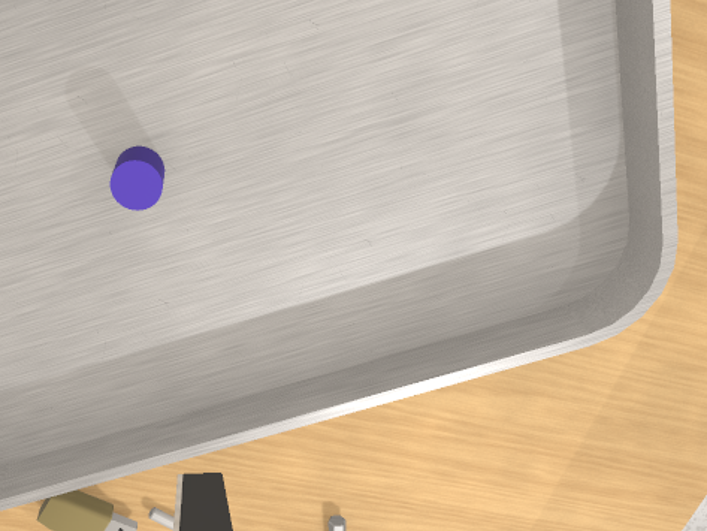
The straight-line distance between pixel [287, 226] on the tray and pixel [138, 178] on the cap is 5 cm.
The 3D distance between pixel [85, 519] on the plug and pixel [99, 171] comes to 14 cm.
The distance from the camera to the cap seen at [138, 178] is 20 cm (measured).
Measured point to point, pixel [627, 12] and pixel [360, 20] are 7 cm apart.
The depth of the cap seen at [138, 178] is 20 cm.
